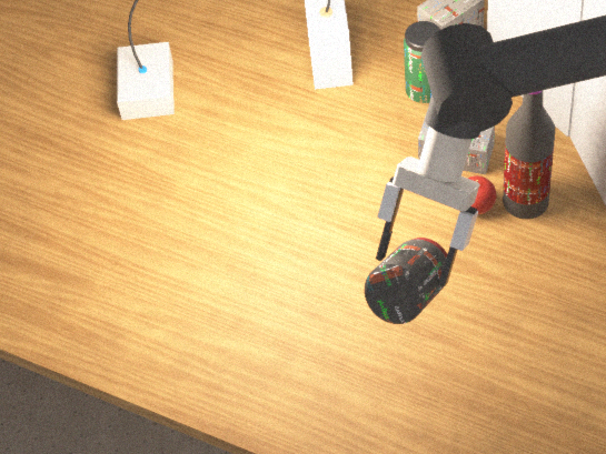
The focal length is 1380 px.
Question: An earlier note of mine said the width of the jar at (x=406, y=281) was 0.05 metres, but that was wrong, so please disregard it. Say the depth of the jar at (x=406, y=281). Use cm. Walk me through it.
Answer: Physical size ≈ 8.1 cm
Edge pixels: (386, 258), (429, 301)
Size in pixels = √((429 - 386)² + (301 - 258)²) = 61 px
Distance from the camera = focal length · physical size / size in pixels = 1380 · 8.1 / 61 = 183.2 cm
